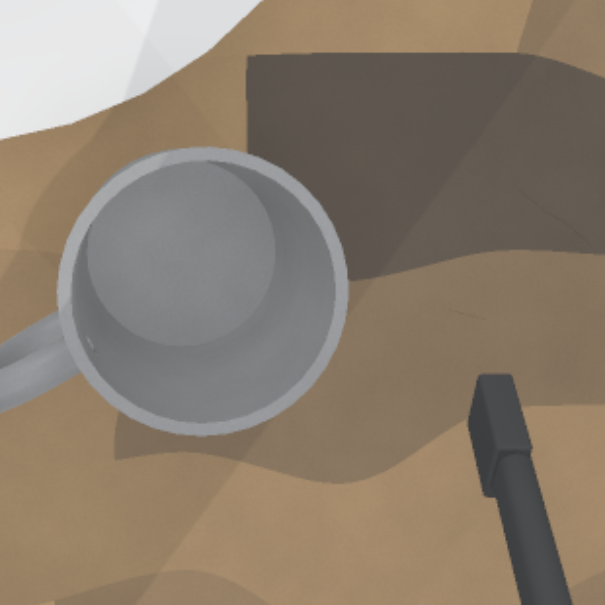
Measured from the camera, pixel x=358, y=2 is 0.315m away.
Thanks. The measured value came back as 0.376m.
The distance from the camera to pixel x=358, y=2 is 0.376m.
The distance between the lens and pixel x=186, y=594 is 0.399m.
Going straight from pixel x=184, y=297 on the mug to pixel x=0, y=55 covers 0.11m.
